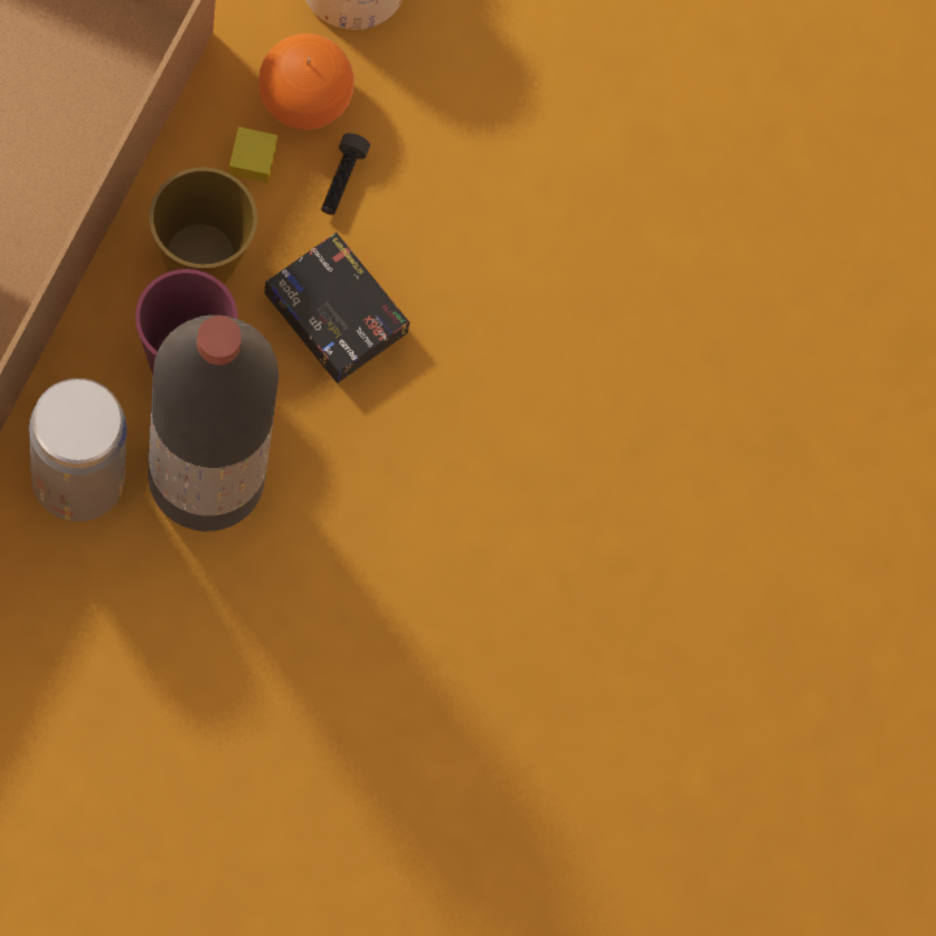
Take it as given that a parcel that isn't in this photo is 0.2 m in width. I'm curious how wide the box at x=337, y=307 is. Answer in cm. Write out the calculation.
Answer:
Depth ~ 320.7 cm
Edges: (297, 259), (375, 355)
Apparent size = sqrt((375 - 297)**2 + (355 - 259)**2) = 124 px
Focal length ~ 4240 px
True size = depth * apparent size / focal length = 320.7 * 124 / 4240 = 9.4 cm
